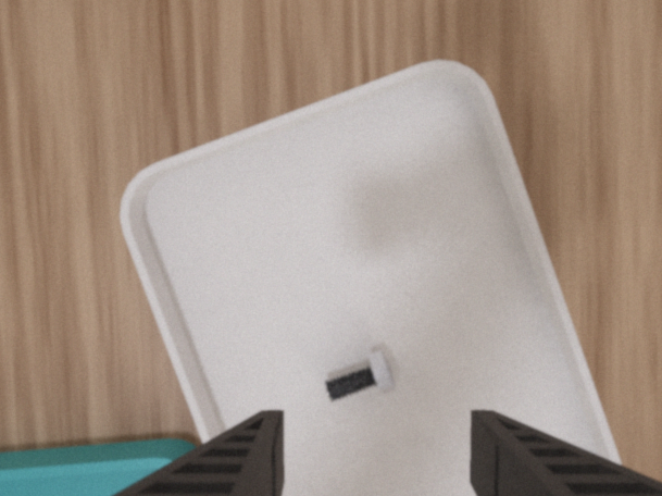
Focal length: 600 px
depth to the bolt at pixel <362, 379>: 0.297 m.
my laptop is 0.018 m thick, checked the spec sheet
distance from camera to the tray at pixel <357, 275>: 0.308 m.
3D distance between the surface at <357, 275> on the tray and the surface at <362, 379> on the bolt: 0.052 m.
